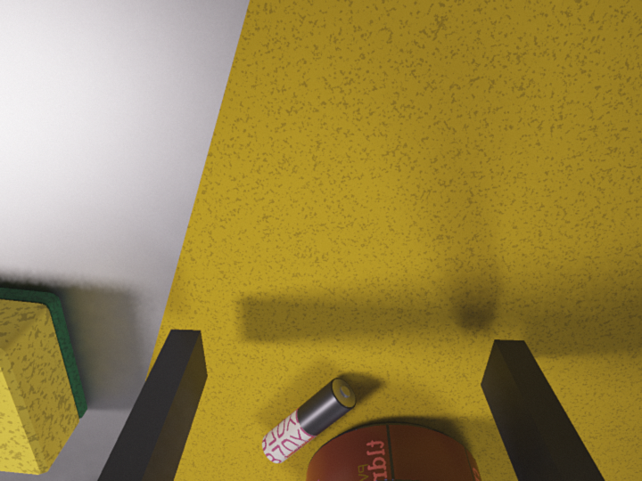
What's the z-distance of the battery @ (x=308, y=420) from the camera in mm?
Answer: 178mm
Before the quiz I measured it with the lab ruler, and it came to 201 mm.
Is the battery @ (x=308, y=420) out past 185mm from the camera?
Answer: yes
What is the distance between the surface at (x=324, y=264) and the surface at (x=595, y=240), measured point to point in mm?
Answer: 107mm
